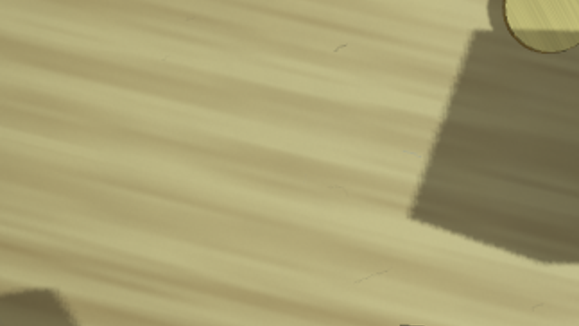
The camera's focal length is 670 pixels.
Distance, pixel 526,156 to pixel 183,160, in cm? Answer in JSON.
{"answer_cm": 8.2}
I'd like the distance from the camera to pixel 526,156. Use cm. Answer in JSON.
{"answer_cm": 16.7}
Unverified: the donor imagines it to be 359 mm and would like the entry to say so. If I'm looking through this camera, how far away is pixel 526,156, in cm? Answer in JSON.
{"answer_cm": 16.7}
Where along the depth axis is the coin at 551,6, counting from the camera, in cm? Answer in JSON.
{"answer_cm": 16.5}
